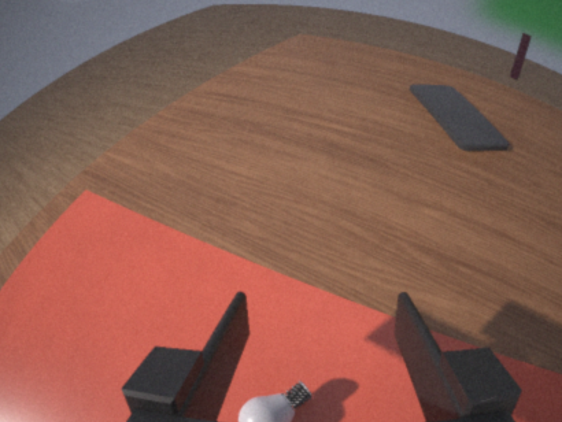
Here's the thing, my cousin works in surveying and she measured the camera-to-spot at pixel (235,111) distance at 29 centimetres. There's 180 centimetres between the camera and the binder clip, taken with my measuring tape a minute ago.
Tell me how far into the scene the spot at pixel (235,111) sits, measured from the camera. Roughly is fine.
29 centimetres.
